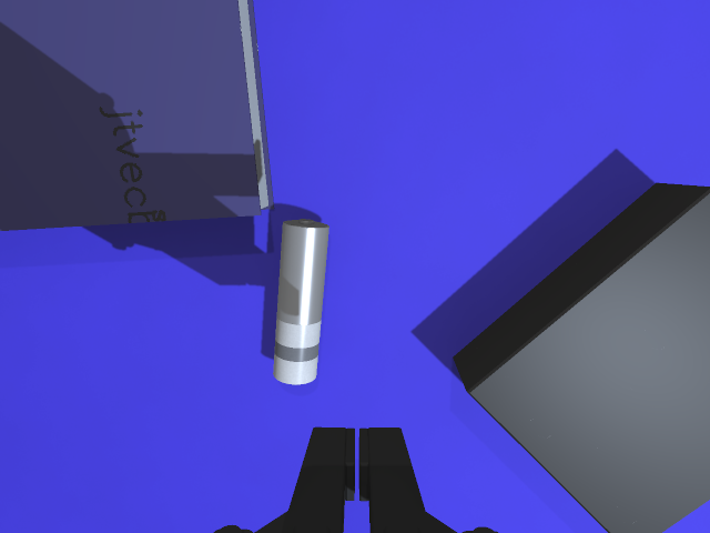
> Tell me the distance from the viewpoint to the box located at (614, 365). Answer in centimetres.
It's roughly 16.6 centimeters from the lens.
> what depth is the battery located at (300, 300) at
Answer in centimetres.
Around 18 centimeters.
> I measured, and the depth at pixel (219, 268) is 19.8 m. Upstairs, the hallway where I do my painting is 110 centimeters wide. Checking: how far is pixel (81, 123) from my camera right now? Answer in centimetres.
Close to 16.3 centimeters.
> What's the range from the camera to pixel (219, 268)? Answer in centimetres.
I think there's been a mix-up: it looks like 19.8 centimeters, not 19.8 m.
